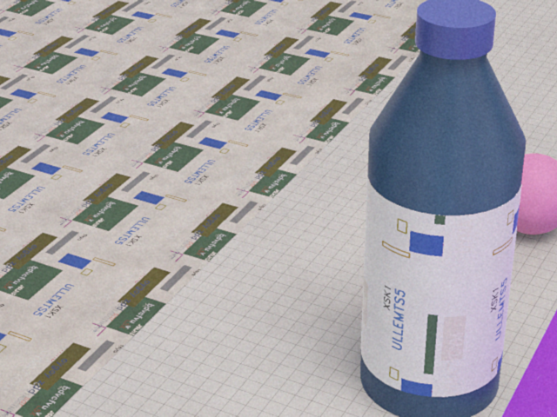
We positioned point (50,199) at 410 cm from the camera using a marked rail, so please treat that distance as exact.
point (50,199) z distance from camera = 410 cm.
